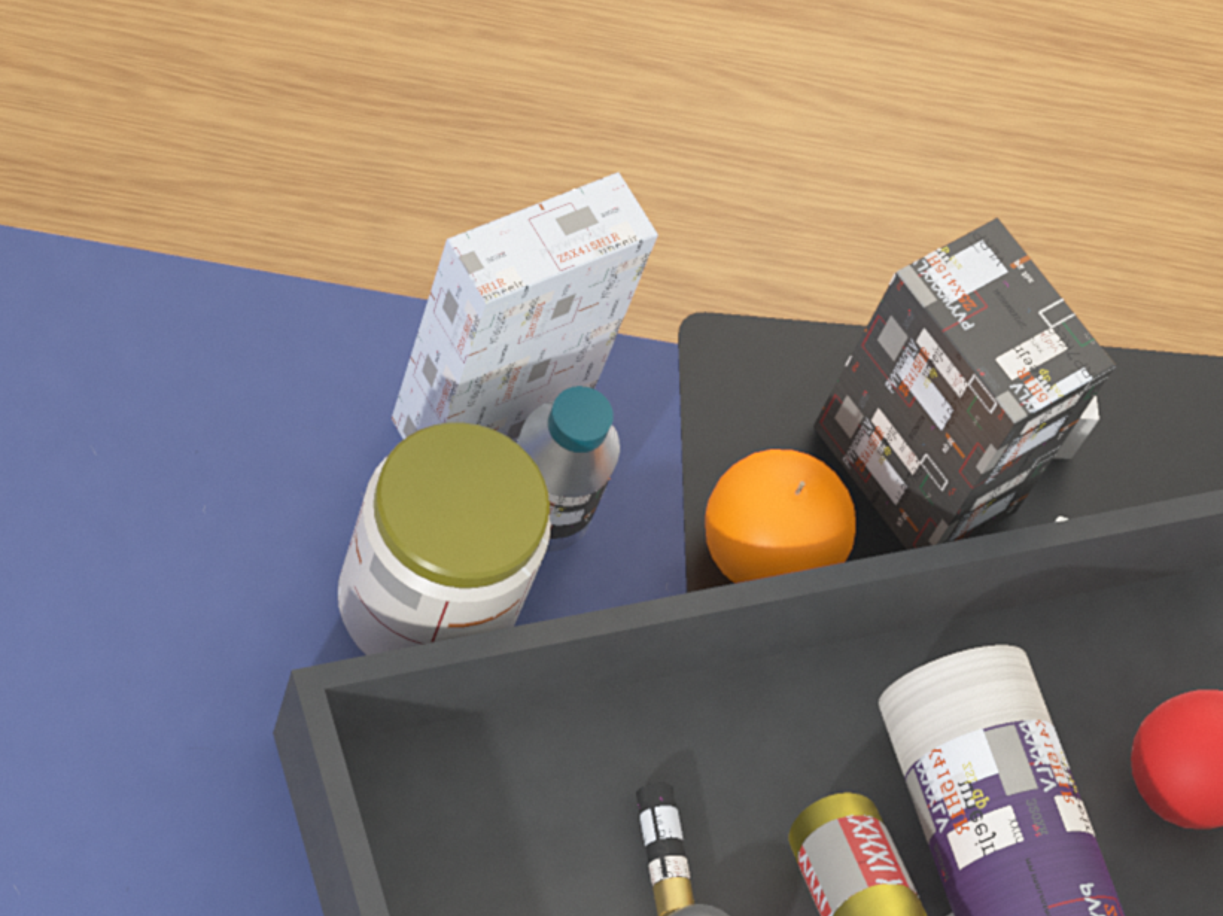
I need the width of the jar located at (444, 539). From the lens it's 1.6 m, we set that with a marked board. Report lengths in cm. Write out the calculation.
Depth ≈ 160.0 cm (your figure)
Edges: (357, 519), (535, 574)
Span in pixels = sqrt((535 - 357)^2 + (574 - 519)^2) = 186 px
Focal length ≈ 3450 px
Physical span = depth * span in pixels / focal length = 160.0 * 186 / 3450 = 8.6 cm
